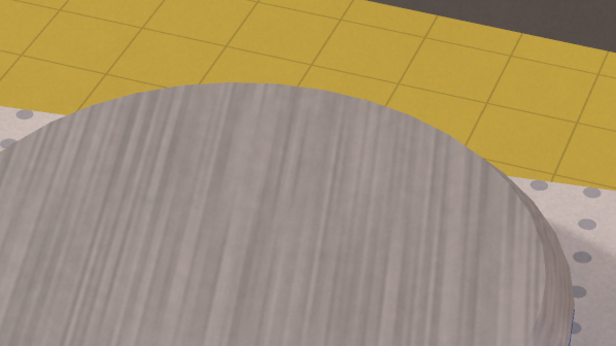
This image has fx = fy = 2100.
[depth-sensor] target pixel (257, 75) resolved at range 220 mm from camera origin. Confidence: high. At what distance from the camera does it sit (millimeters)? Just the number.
220
